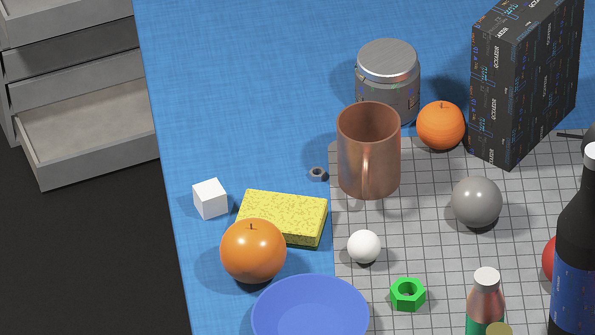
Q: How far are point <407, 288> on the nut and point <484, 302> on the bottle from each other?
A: 0.18 m.
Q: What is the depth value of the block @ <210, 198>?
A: 2.36 m.
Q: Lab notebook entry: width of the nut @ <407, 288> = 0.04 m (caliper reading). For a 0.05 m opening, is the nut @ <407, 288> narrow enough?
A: Yes.
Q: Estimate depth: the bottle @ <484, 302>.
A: 1.94 m.
